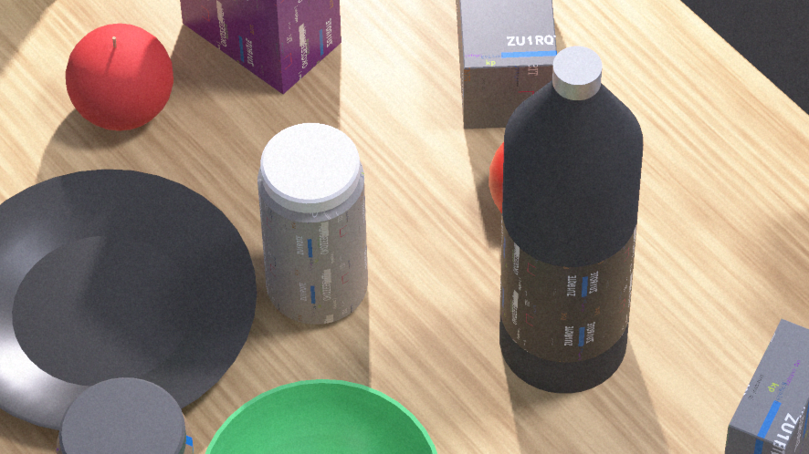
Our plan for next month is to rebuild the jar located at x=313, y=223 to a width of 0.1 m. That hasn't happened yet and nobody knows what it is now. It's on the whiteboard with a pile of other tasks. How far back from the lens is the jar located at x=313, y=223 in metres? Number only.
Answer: 2.09
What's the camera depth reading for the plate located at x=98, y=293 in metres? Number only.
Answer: 2.21
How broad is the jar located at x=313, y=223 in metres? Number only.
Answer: 0.07
